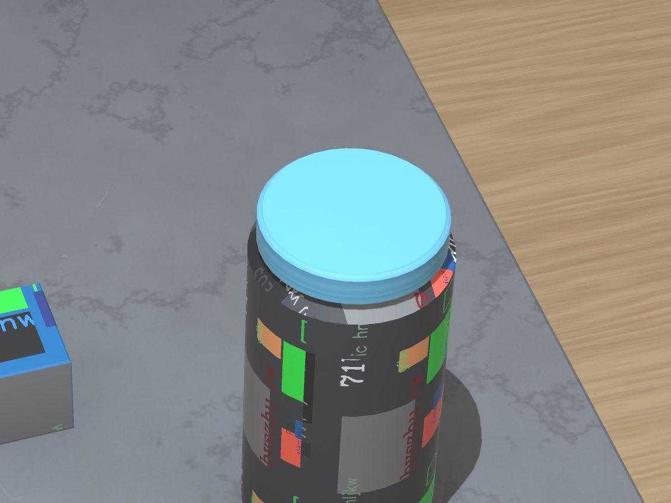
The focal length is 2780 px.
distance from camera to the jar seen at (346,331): 0.973 m.
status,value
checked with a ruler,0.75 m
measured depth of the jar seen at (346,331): 0.75 m.
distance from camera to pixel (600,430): 0.864 m.
